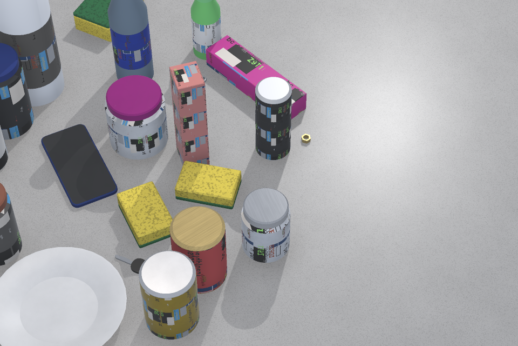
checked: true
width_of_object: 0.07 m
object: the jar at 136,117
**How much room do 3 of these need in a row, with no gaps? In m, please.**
0.21 m

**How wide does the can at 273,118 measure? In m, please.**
0.04 m

